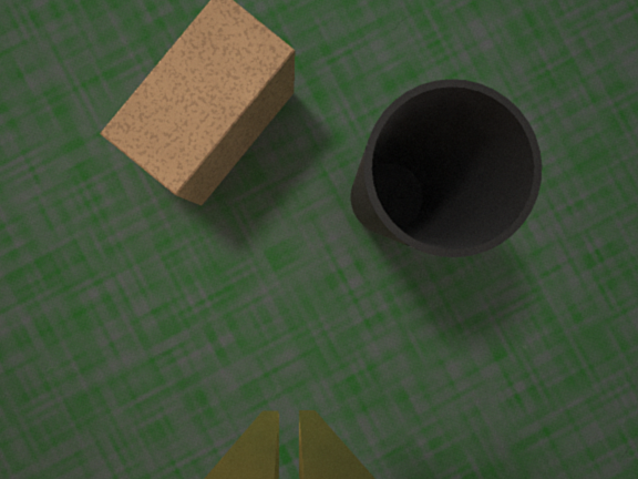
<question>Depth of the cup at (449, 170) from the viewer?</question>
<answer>approximately 22.4 centimetres</answer>
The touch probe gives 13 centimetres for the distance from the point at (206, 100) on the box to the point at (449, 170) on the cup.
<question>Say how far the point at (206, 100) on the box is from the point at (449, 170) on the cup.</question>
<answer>13 centimetres</answer>
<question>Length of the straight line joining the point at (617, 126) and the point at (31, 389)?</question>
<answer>approximately 40.5 centimetres</answer>
